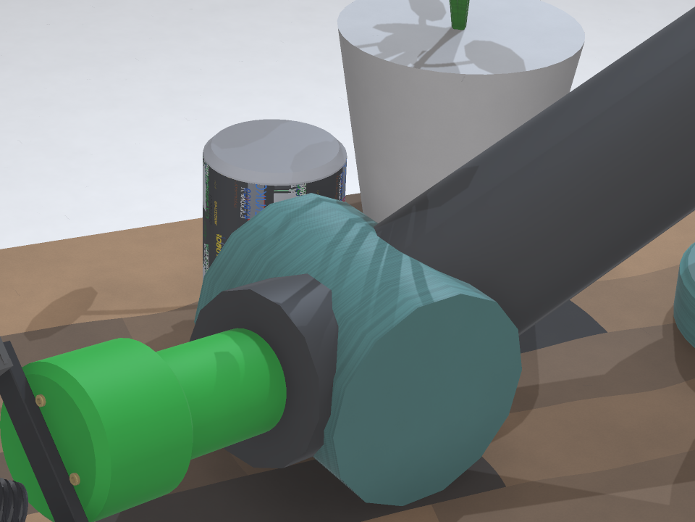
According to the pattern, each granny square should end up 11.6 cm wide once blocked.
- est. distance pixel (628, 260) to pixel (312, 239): 28.8 cm.
